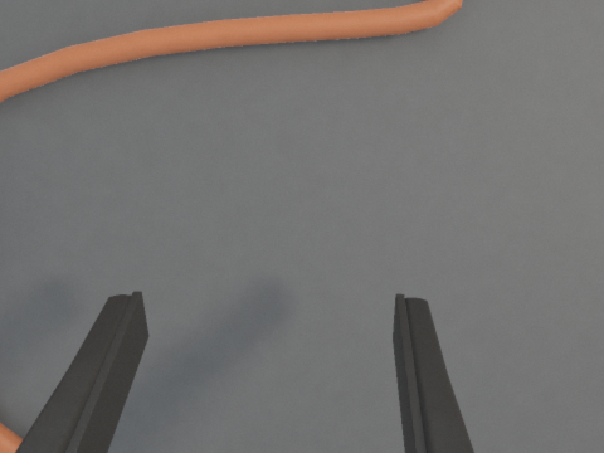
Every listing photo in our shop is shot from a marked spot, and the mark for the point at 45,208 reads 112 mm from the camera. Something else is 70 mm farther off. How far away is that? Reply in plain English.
That comes to 182 mm.
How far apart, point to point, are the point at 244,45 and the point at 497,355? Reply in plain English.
The vector from the point at 244,45 to the point at 497,355 has a length of 64 mm.
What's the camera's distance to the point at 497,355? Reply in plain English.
The depth of the point at 497,355 is 111 mm.
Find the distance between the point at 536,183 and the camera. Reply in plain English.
The point at 536,183 sits 107 mm from the camera.
